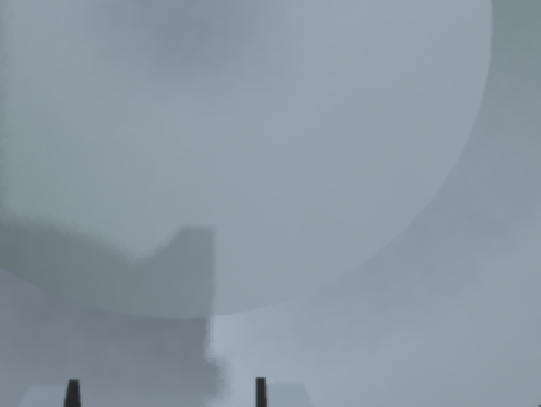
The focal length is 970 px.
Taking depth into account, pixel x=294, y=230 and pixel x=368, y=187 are 2 centimetres apart.
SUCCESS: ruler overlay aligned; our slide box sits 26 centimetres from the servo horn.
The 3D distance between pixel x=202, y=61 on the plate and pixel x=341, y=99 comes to 3.2 centimetres.
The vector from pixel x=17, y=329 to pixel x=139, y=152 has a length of 5.5 centimetres.
